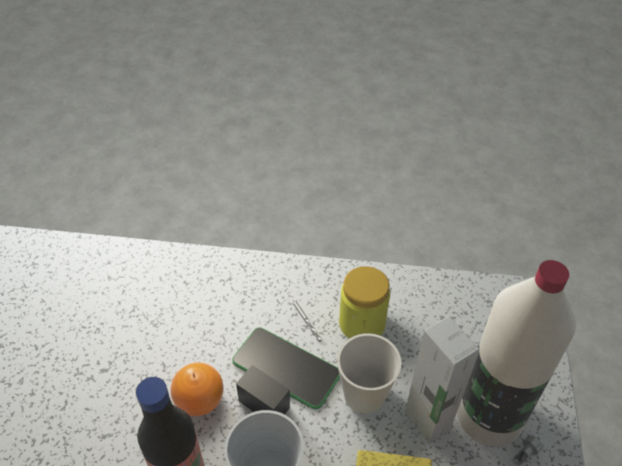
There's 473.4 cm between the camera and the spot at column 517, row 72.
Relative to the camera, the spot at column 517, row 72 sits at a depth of 473.4 cm.
